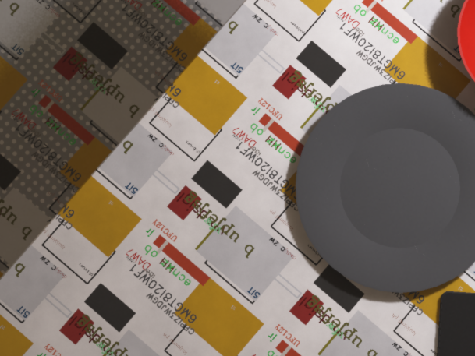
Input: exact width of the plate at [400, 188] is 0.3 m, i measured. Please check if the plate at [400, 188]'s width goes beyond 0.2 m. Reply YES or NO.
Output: YES
